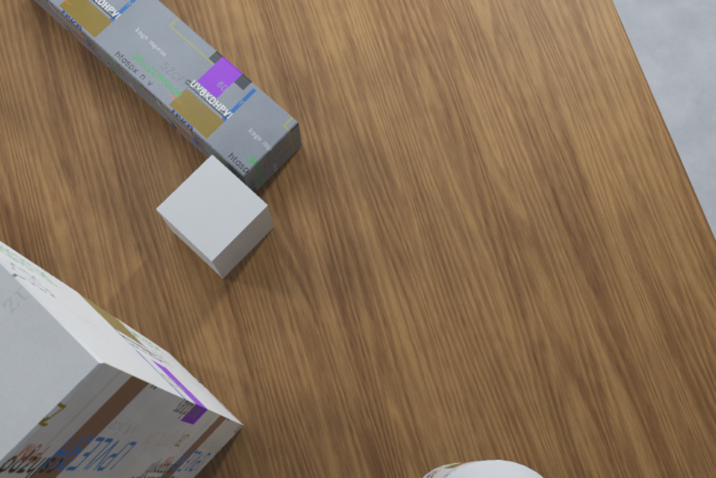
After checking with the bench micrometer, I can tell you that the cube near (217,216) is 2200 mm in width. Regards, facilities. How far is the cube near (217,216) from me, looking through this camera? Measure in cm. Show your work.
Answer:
2200 mm can't be right, so I'll go by the picture.
Real size ≈ 5.6 cm
Edges: (183, 182), (251, 248)
Size in pixels = √((251 - 183)² + (248 - 182)²) = 95 px
Focal length ≈ 870 px
Depth = focal length · real size / size in pixels = 870 · 5.6 / 95 = 51.3 cm
